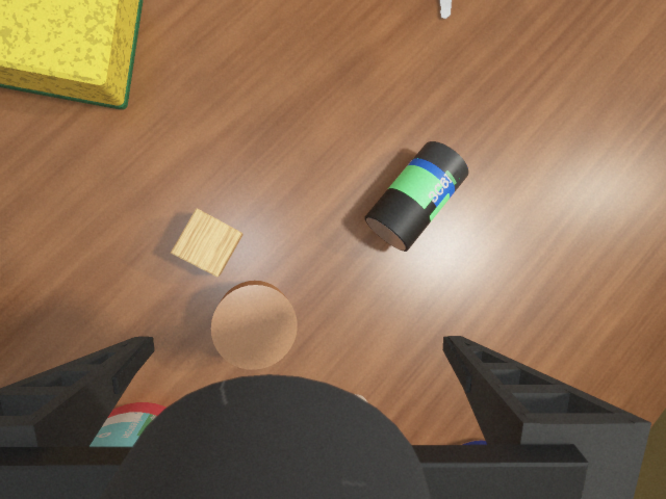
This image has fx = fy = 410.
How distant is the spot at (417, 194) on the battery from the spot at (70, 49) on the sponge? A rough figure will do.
0.19 meters
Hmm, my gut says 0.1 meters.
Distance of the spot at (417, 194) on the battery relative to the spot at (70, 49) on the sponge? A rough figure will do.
0.19 meters
